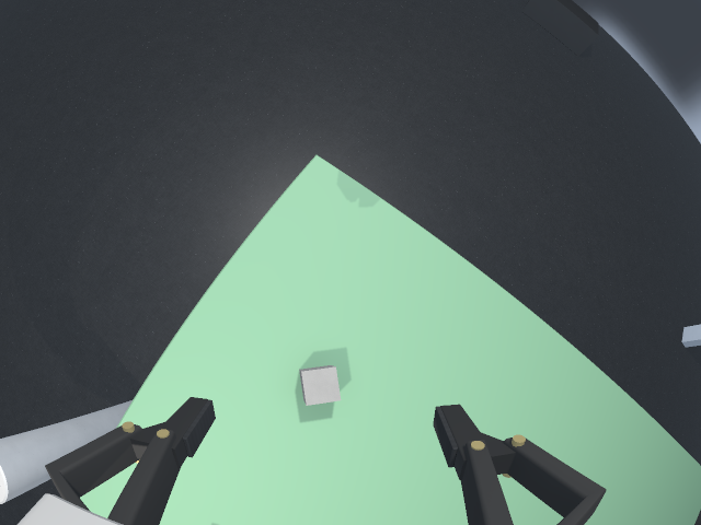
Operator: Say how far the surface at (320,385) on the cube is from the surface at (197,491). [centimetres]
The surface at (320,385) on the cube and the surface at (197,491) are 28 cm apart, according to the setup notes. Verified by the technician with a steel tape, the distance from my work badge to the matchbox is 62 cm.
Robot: The direct distance between the surface at (320,385) on the cube and the surface at (197,491) works out to 28 cm.
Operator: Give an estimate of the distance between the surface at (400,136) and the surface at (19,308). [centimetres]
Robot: The direct distance between the surface at (400,136) and the surface at (19,308) works out to 235.5 cm.
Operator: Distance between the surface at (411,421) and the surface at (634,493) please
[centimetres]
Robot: The Euclidean distance from the surface at (411,421) to the surface at (634,493) measures 82.3 cm.
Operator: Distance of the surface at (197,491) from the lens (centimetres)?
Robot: The camera is separated from the surface at (197,491) by 42.2 cm.
